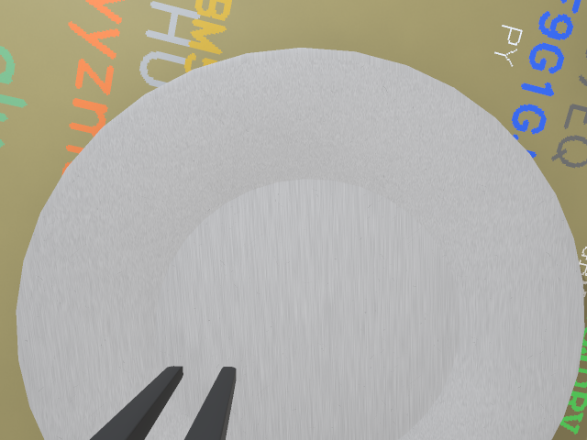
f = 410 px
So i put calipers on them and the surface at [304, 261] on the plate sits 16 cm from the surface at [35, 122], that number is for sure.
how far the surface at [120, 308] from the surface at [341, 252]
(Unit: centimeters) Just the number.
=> 12
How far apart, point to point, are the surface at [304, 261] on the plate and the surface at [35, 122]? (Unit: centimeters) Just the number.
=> 16
